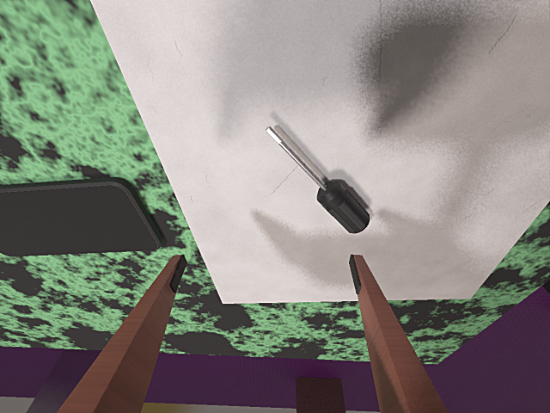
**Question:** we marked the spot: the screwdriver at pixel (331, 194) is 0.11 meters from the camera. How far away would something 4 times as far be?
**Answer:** 0.44 meters

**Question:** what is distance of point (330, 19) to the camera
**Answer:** around 0.079 meters

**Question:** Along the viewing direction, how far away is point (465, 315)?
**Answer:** around 0.202 meters

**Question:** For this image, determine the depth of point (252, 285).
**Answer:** around 0.18 meters

